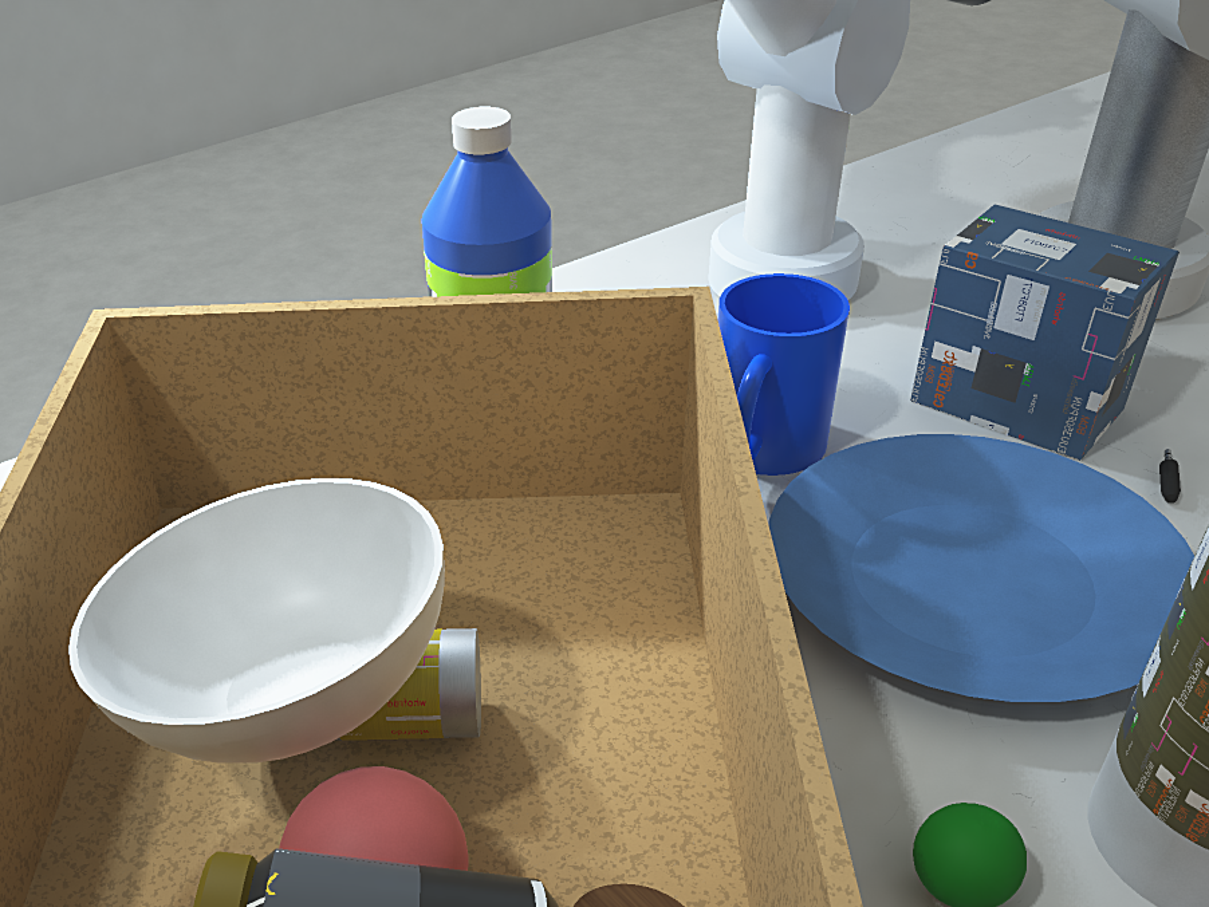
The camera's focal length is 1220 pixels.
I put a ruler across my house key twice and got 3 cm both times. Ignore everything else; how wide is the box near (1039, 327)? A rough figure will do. About 11 cm
